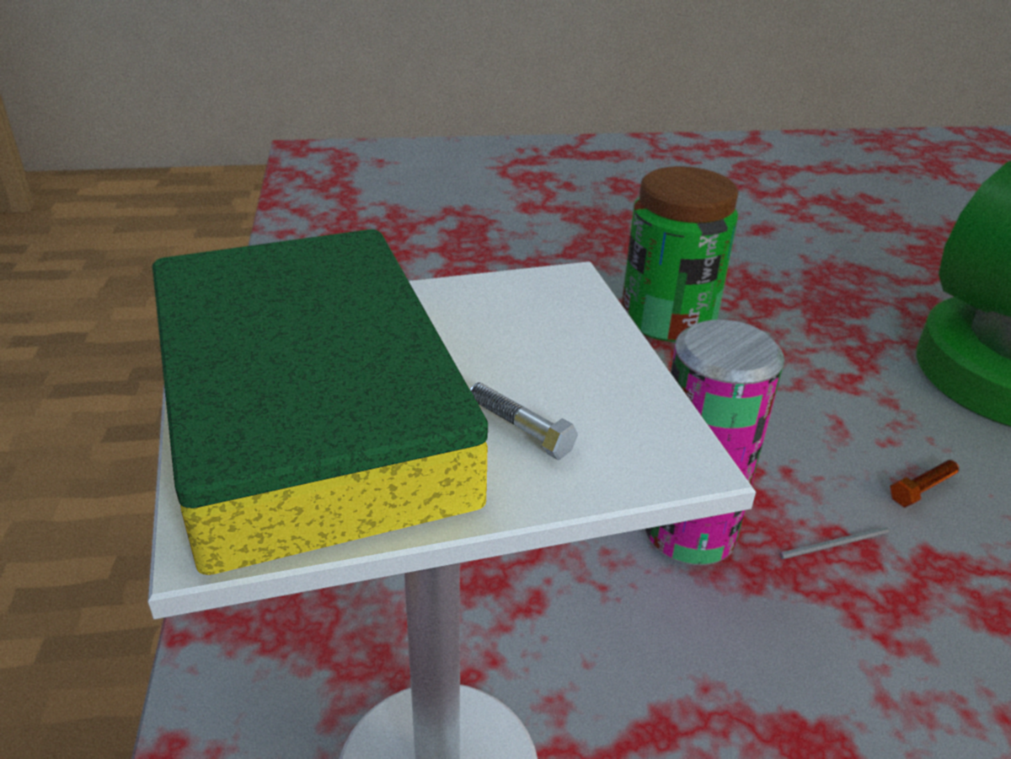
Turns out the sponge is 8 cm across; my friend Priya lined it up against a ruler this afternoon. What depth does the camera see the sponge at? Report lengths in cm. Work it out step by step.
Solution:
Physical size = 8.0 cm, as given
Endpoints: (168, 420), (448, 352)
Size in the image = √((448 - 168)² + (420 - 352)²) = 288 px
Focal length ≈ 870 px
Depth = focal length × physical size / size in the image = 870 × 8.0 / 288 = 24.2 cm
